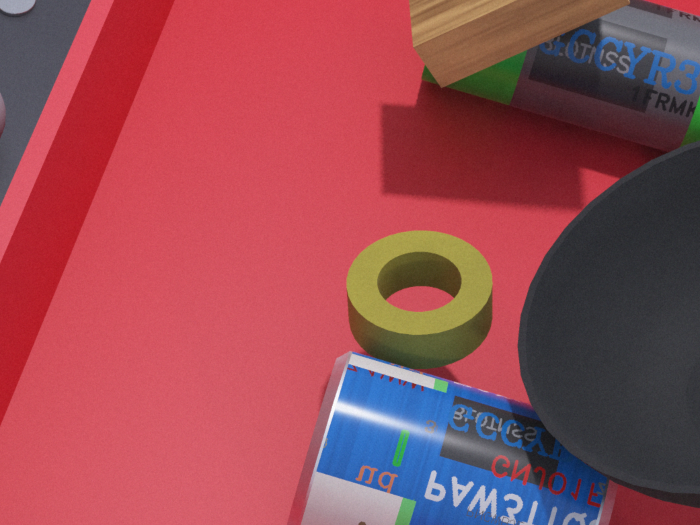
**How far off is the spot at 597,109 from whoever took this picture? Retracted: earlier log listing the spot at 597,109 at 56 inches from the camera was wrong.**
approximately 35.1 inches

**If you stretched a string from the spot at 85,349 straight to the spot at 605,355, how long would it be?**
approximately 8.1 inches

